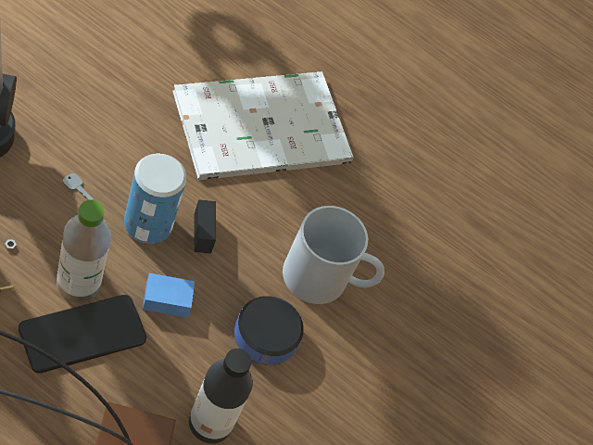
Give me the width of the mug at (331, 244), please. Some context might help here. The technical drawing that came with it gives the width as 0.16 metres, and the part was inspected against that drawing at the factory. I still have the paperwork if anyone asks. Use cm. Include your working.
Actual size = 16.0 cm (your figure)
Answer: 16.0 cm
